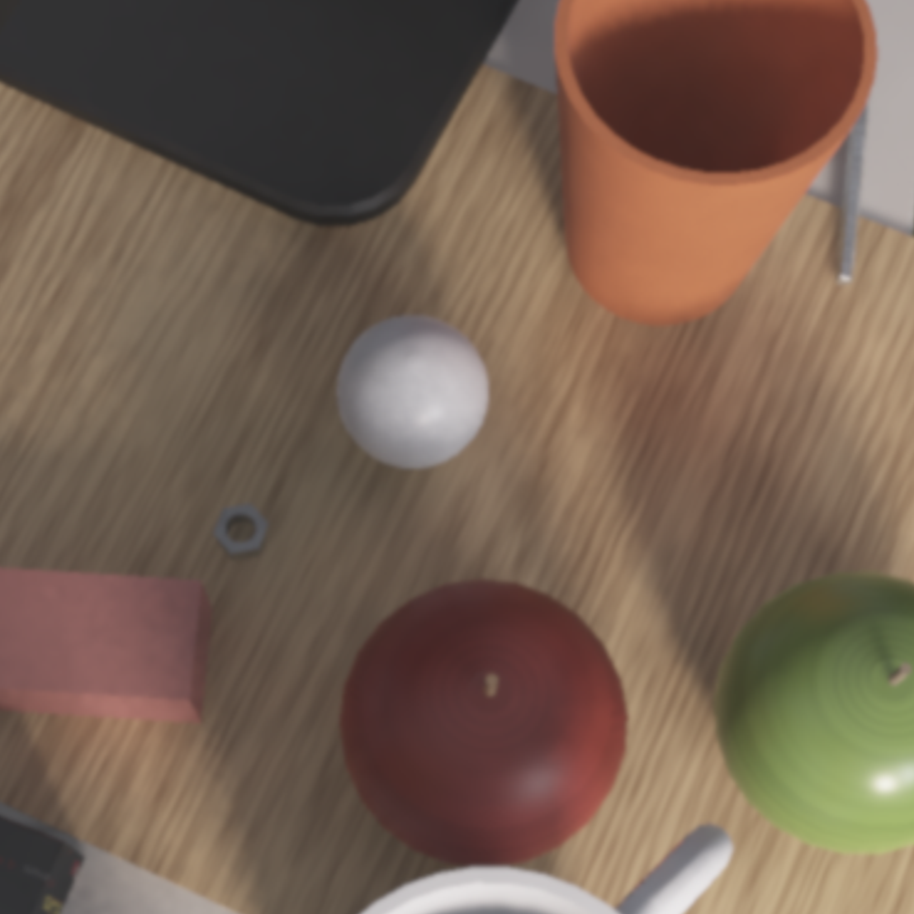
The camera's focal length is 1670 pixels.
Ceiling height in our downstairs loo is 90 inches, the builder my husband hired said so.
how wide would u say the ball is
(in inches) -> Around 1.5 inches, I'd say.
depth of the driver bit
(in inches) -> That's 18.7 inches.
